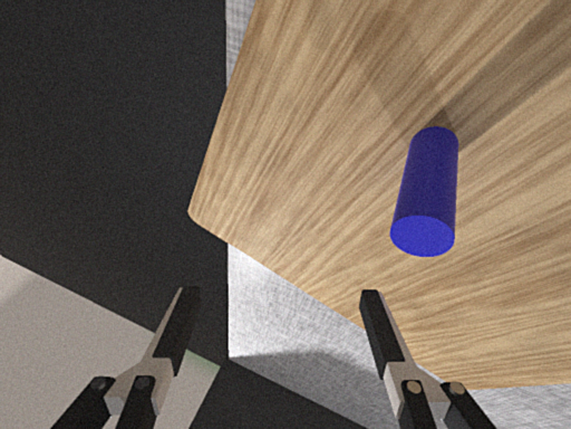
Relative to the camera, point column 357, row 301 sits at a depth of 378 millimeters.
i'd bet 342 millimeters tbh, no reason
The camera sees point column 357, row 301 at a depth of 378 millimeters.
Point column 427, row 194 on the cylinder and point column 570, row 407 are 408 millimeters apart.
